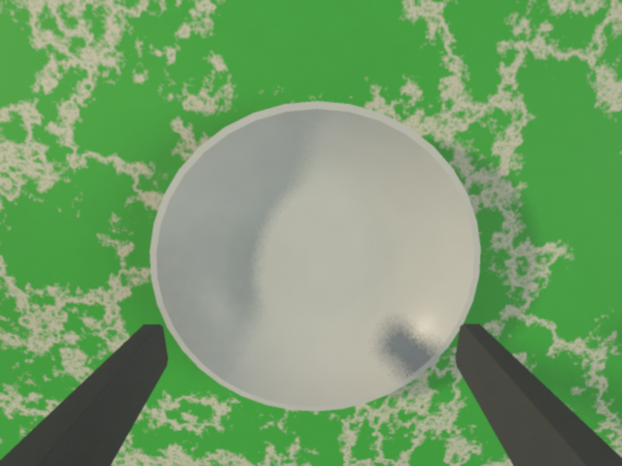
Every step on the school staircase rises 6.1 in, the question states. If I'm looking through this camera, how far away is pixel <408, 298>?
7.1 in.
